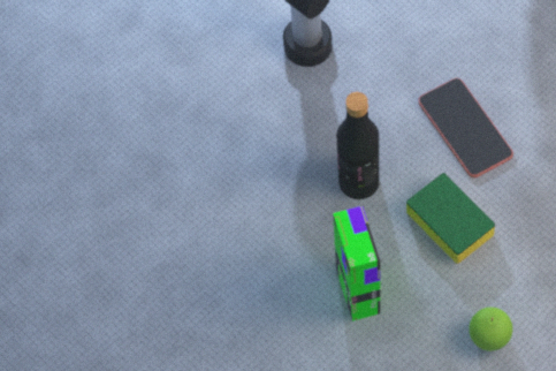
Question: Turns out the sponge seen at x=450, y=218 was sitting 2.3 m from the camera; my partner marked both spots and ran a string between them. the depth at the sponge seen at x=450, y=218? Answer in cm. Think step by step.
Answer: Depth = 230.0 cm (your figure)
There's nothing to calculate: the depth is 230.0 cm.
